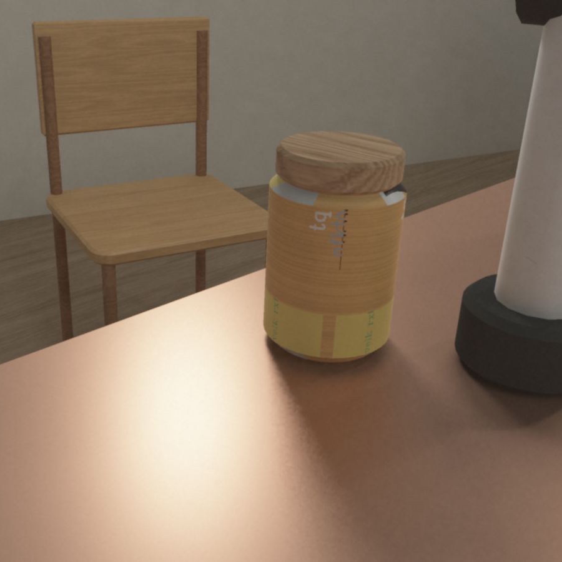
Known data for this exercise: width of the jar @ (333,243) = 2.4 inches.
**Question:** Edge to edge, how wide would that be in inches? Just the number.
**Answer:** 2.4

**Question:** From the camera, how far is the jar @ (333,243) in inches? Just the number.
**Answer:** 13.2

